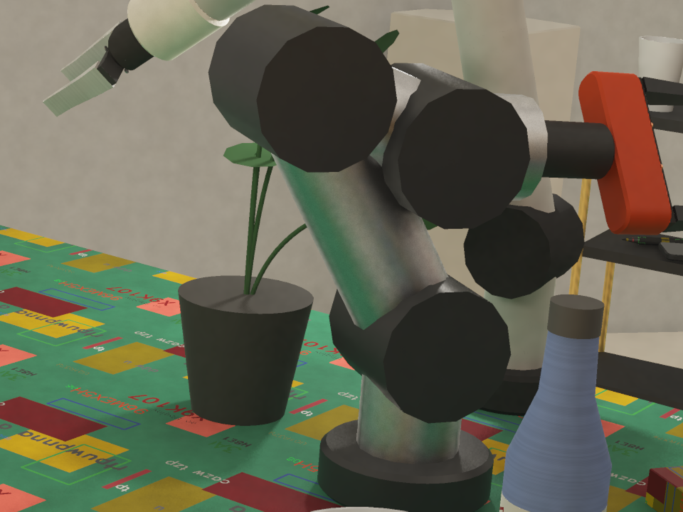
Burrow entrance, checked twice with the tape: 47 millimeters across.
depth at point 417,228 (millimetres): 1223
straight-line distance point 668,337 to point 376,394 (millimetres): 3567
